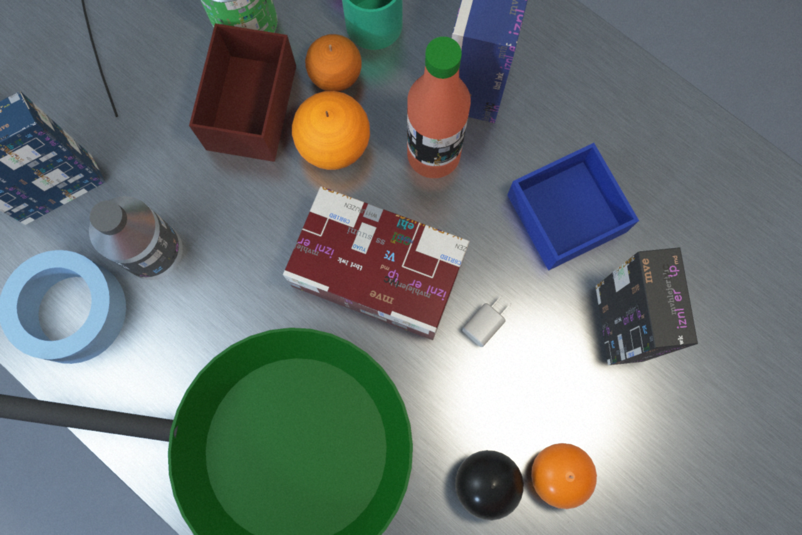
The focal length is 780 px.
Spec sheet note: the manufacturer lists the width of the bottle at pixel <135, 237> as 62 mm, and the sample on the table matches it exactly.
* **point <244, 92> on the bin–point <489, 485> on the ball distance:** 507 mm
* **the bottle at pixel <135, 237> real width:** 62 mm
